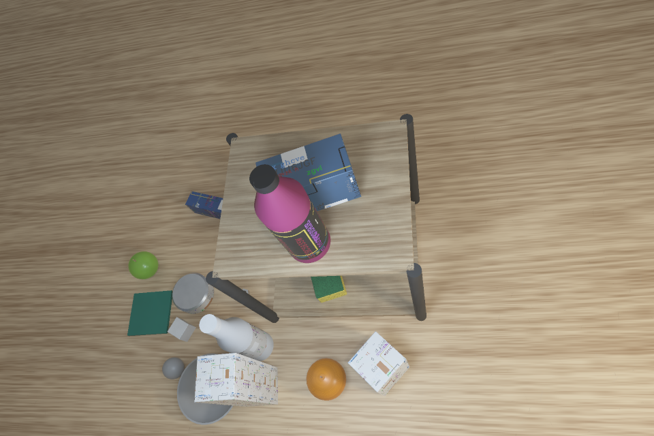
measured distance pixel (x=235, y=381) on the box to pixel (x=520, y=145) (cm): 74.4
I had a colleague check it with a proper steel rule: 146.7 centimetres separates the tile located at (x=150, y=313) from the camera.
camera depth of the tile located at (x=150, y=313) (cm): 146.7
